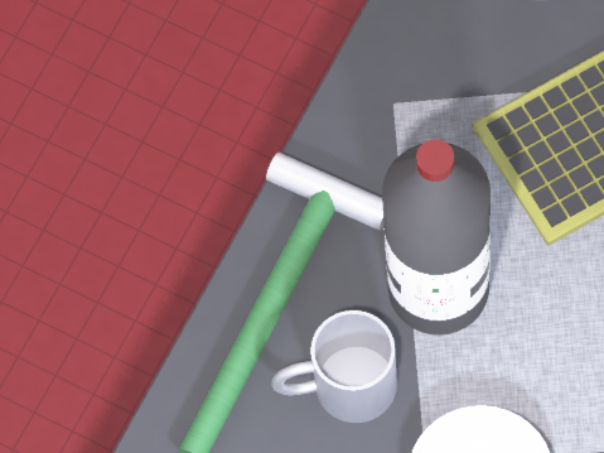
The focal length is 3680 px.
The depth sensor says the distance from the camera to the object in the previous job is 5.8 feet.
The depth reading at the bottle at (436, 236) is 9.7 feet.
